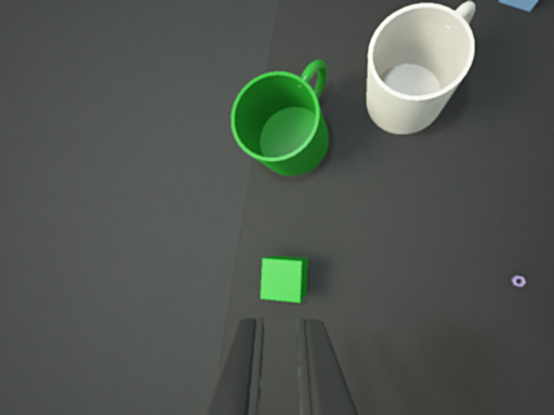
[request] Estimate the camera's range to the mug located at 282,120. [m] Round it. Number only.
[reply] 0.43
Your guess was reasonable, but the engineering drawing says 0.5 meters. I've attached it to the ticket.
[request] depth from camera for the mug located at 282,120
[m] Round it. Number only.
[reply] 0.5
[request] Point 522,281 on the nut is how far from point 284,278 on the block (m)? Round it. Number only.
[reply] 0.29
